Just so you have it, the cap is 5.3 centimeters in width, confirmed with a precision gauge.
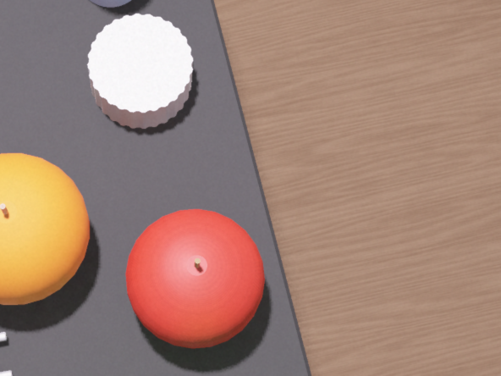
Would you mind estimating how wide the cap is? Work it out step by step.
Real span = 5.3 cm (from the question)
There's nothing to calculate: the width is 5.3 cm.
